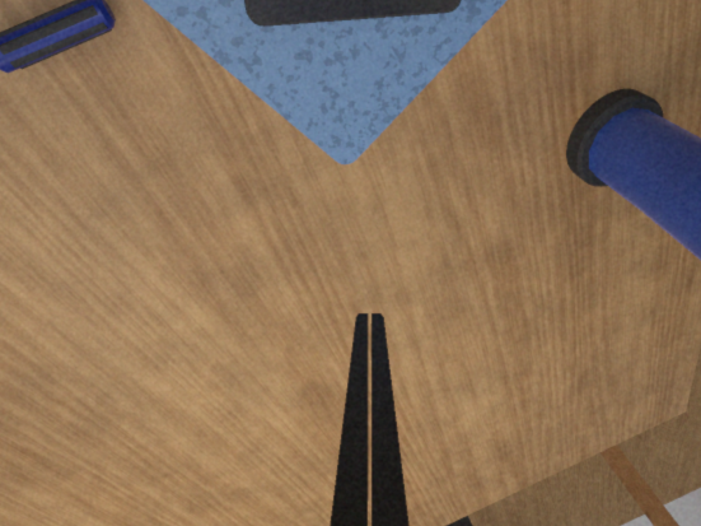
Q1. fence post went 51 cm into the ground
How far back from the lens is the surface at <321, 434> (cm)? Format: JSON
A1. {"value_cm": 64.3}

